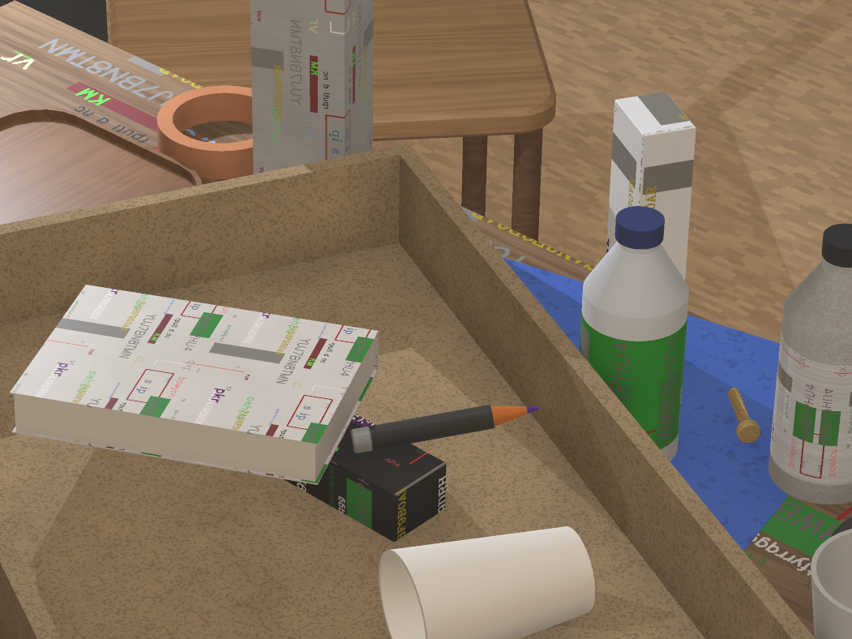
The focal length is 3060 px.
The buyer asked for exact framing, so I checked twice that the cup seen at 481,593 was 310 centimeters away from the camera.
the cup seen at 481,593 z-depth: 310 centimeters
